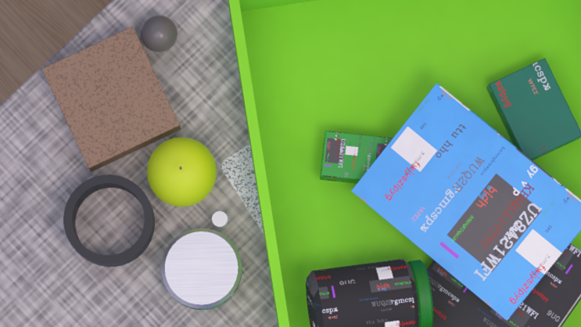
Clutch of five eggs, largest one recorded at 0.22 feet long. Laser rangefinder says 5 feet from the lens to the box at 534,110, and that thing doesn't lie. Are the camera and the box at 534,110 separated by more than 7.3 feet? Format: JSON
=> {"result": false}
